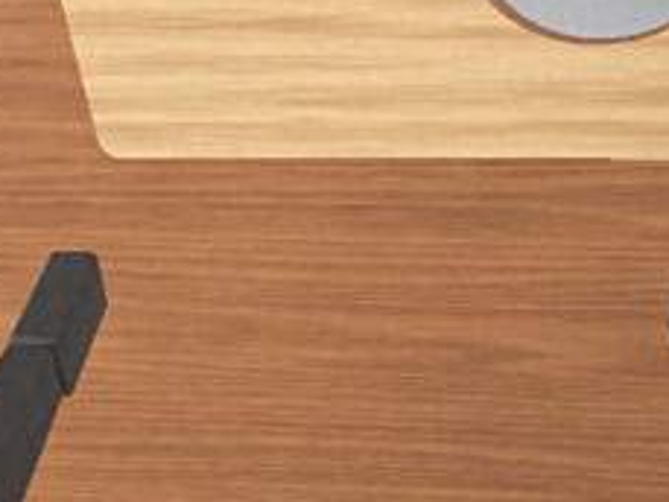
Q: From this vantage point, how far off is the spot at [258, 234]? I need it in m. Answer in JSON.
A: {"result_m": 0.406}
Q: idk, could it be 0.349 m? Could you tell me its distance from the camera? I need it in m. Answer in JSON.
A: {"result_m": 0.406}
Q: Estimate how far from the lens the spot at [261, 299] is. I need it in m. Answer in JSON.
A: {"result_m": 0.434}
